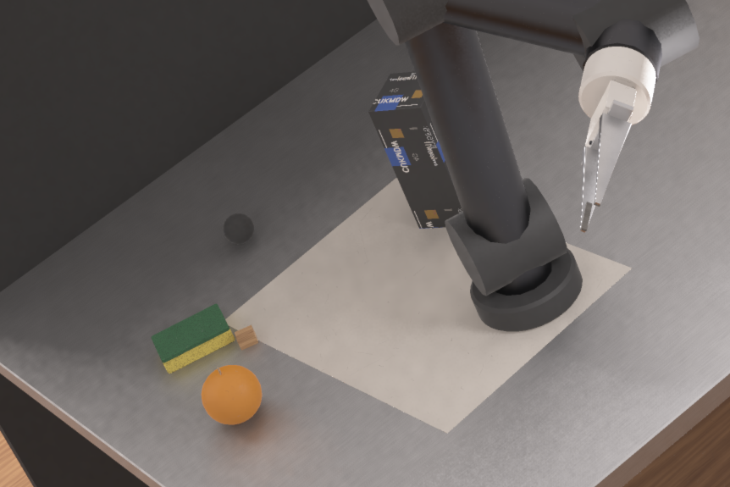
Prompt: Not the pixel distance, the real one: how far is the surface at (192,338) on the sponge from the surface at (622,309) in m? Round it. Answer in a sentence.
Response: It comes to 0.5 m.

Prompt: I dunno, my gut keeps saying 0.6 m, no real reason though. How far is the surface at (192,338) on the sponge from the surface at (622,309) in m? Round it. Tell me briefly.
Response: Approximately 0.5 m.

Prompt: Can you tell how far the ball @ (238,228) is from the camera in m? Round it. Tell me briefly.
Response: Roughly 3.2 m.

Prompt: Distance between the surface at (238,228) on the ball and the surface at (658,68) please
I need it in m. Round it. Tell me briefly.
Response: Roughly 0.9 m.

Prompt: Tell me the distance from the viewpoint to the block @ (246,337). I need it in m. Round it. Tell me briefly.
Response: About 3 m.

